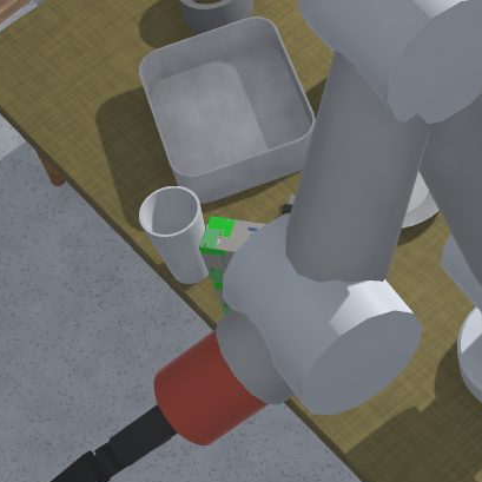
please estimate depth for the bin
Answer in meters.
1.74

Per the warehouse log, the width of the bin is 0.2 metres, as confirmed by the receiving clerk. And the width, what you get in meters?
0.2

